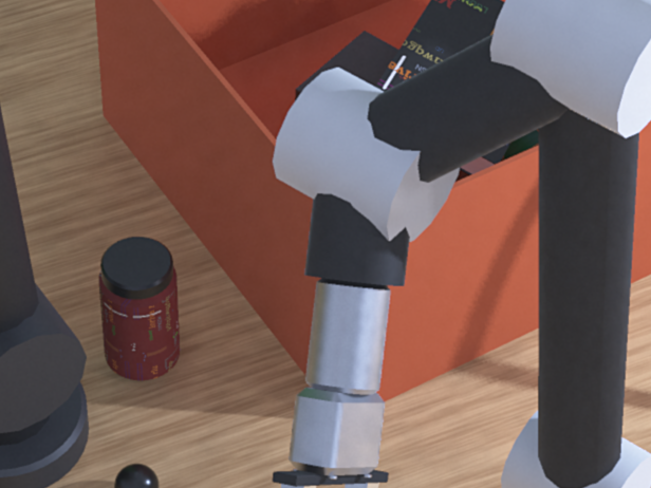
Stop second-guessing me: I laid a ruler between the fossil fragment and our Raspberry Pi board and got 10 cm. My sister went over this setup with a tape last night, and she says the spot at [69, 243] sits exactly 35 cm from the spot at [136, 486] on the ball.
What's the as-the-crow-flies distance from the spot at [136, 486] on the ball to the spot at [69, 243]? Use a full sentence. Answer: The vector from the spot at [136, 486] on the ball to the spot at [69, 243] has a length of 35 cm.
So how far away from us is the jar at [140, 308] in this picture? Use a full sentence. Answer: The range from the camera to the jar at [140, 308] is 224 cm.
